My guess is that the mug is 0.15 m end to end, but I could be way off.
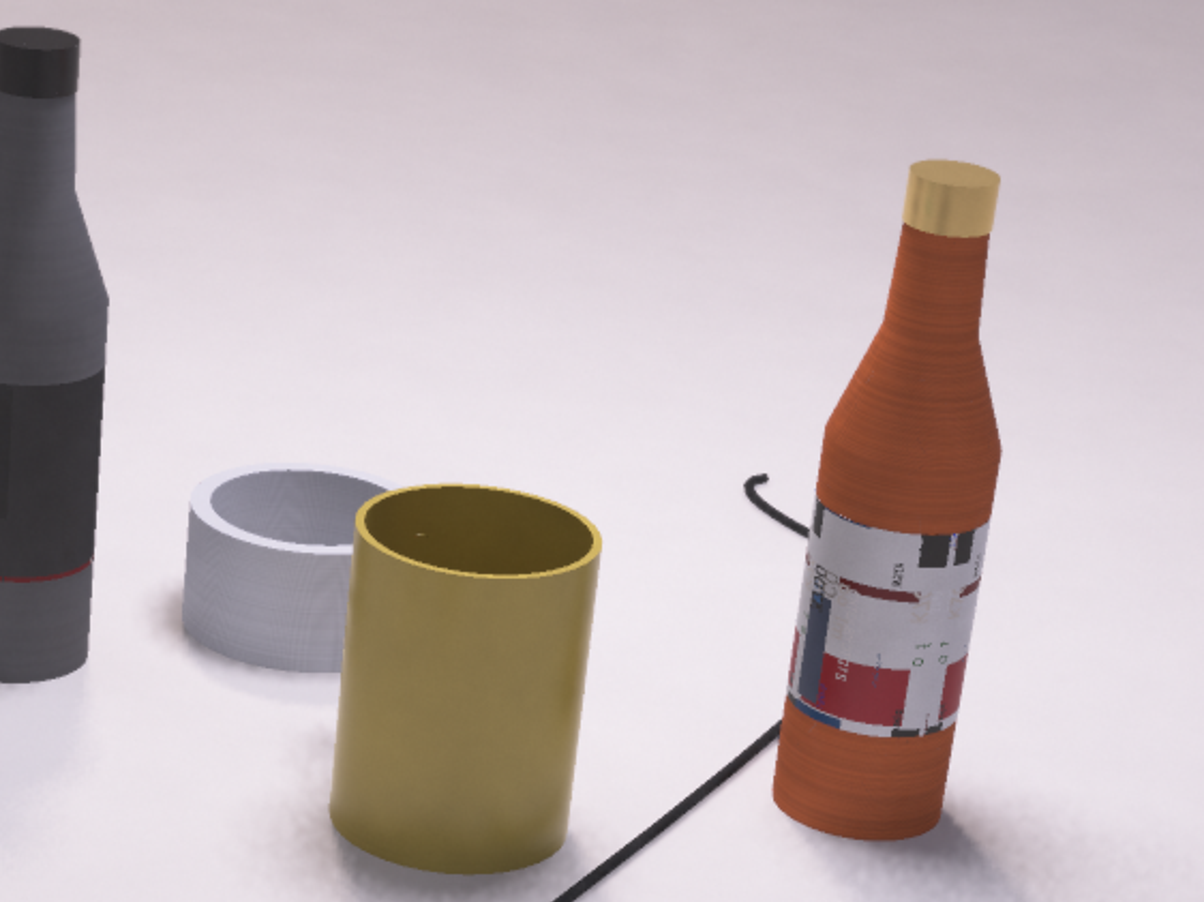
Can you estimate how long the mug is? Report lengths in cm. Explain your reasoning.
Distance from the camera ≈ 127.8 cm
Edge pixels: (447, 873), (482, 485)
Size in the image = √((482 - 447)² + (873 - 485)²) = 390 px
Focal length ≈ 3780 px
Actual size = distance from the camera × size in the image / focal length = 127.8 × 390 / 3780 = 13.2 cm
